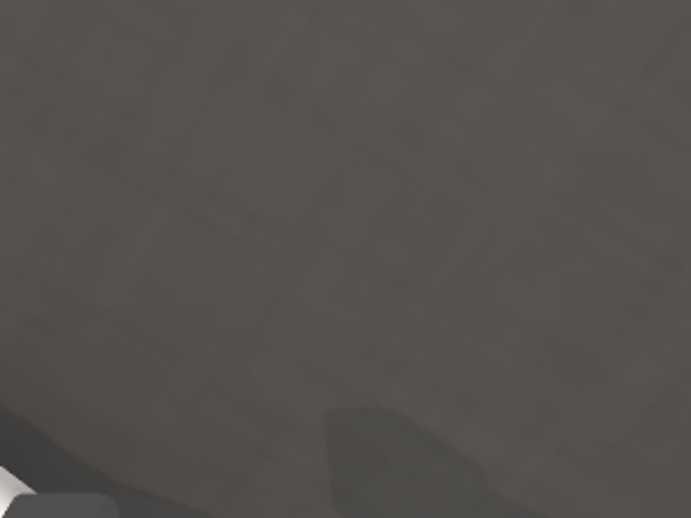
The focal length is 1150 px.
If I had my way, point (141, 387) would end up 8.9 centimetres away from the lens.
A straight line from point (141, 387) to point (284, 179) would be 3 centimetres long.
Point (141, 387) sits 12.6 centimetres from the camera.
